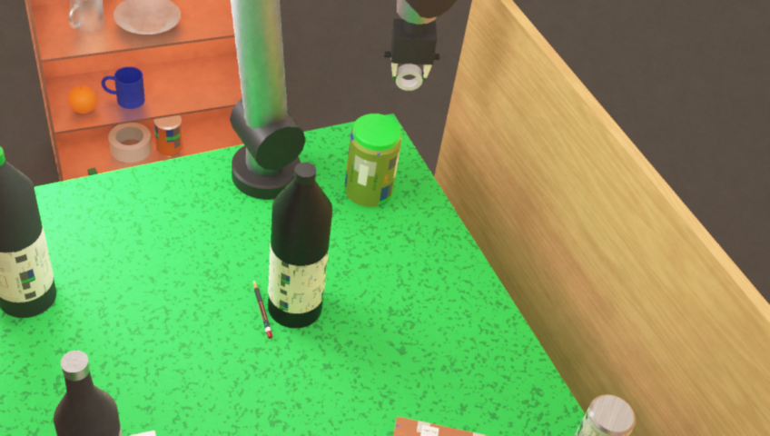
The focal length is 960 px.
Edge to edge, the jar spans 0.09 m.
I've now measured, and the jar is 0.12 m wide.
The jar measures 0.12 m across.
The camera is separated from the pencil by 2.12 m.
